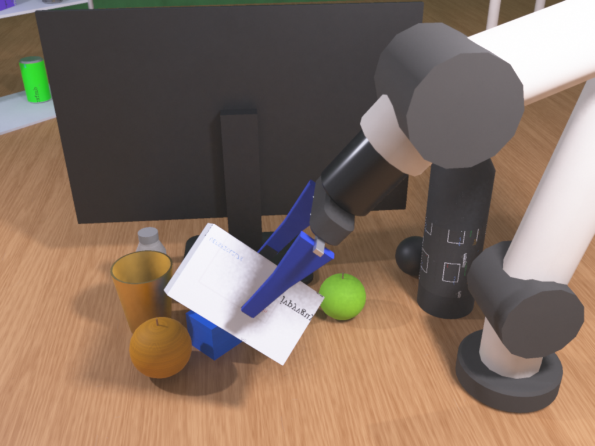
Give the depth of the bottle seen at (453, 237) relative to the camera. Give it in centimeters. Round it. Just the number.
89
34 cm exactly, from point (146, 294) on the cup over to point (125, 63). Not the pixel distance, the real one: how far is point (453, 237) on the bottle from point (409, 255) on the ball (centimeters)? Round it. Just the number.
14
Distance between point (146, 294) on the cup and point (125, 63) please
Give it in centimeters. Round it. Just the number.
34
